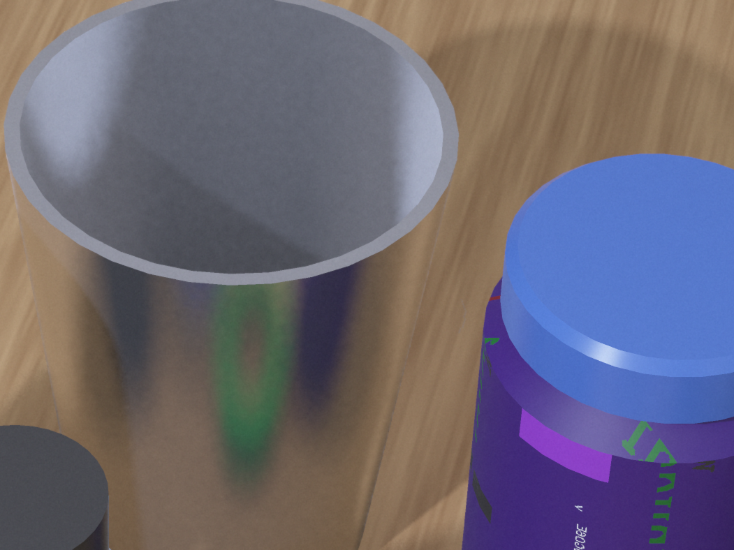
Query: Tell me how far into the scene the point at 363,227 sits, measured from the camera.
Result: 71.1 centimeters
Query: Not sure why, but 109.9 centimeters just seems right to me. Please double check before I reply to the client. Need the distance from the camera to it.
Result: 71.1 centimeters
